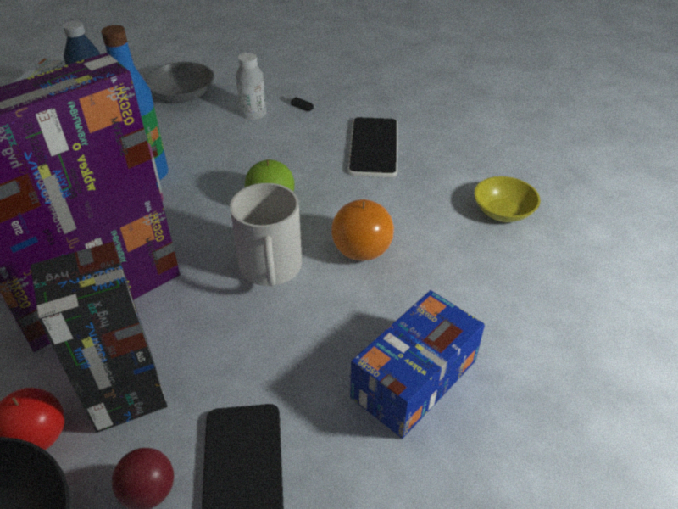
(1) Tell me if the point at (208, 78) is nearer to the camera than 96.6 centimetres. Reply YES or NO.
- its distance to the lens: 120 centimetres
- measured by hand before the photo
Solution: NO
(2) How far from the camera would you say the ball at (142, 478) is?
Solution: about 59 centimetres
